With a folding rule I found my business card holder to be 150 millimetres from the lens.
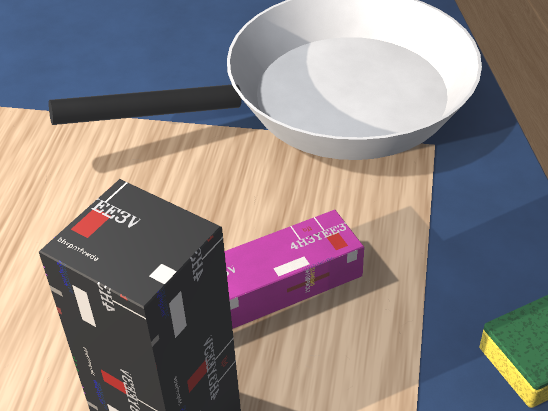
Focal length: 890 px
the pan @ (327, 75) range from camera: 897 millimetres
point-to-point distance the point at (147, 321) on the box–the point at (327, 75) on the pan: 490 millimetres
